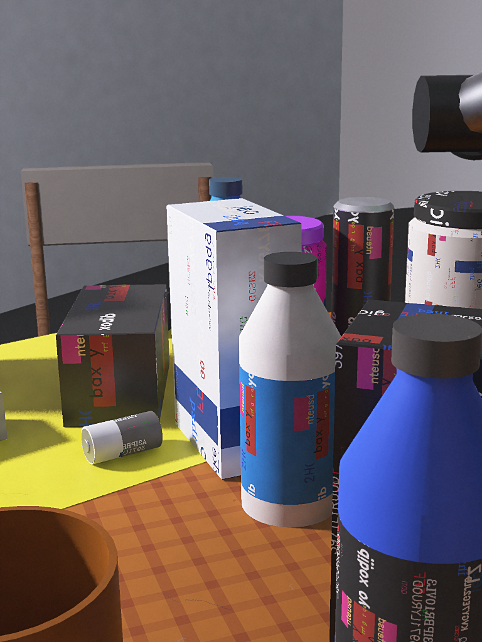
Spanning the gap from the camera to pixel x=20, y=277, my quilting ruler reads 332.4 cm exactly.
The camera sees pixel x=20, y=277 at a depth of 332.4 cm.
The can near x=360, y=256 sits 66.8 cm from the camera.
